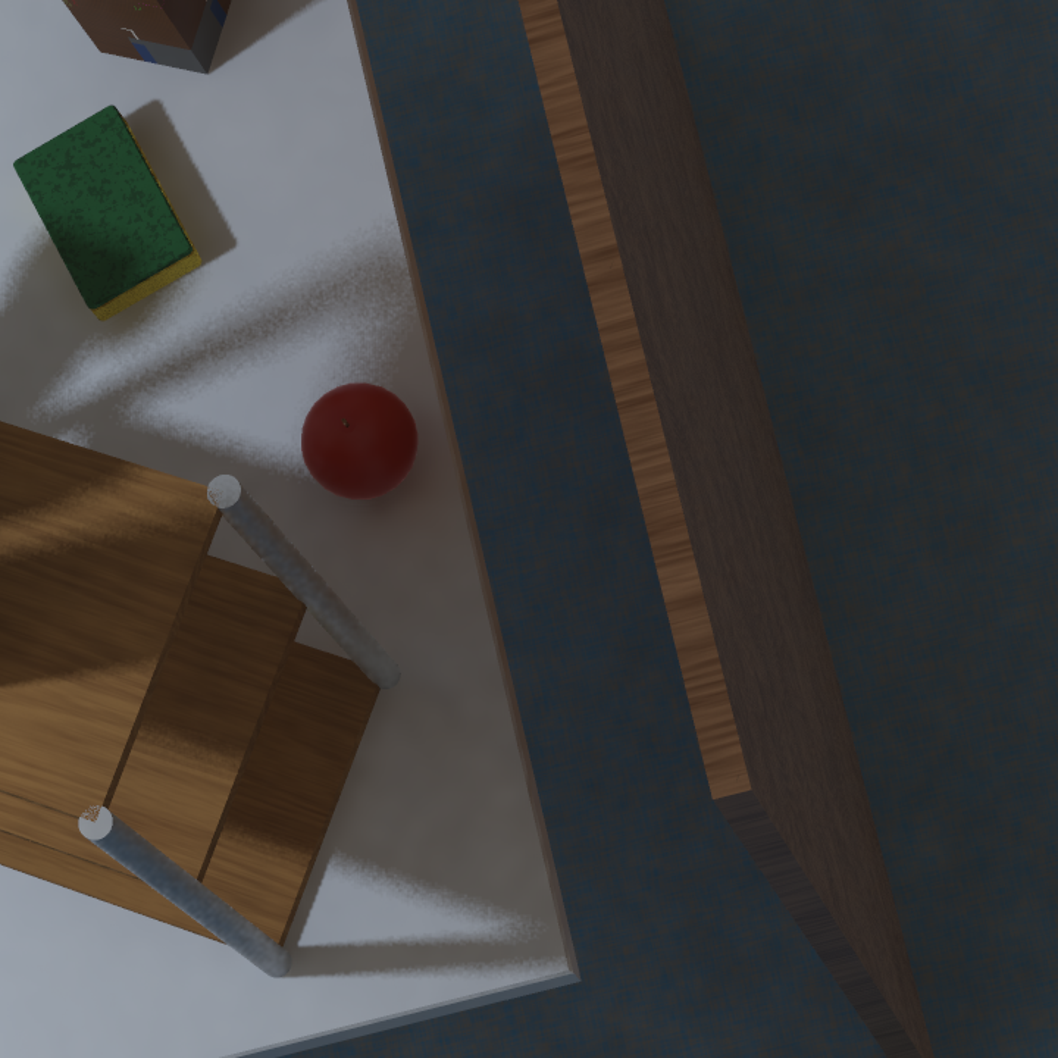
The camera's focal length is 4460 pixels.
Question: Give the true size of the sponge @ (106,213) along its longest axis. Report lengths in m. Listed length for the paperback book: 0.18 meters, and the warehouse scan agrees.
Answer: 0.12 meters

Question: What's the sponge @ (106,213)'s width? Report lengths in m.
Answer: 0.08 meters

